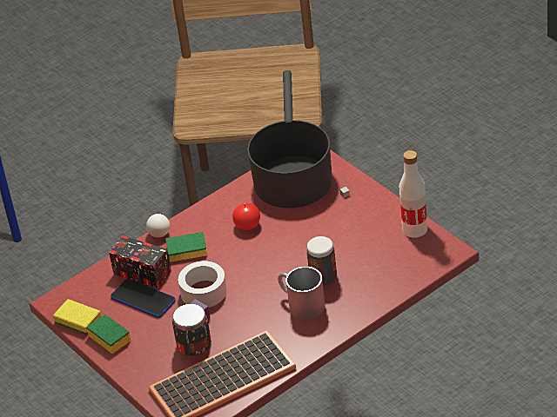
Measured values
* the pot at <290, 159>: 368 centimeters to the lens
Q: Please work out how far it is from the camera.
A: 368 centimeters
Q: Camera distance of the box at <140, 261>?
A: 341 centimeters
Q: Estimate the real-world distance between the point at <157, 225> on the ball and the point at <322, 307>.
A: 39 centimeters
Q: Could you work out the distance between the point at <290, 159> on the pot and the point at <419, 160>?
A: 111 centimeters
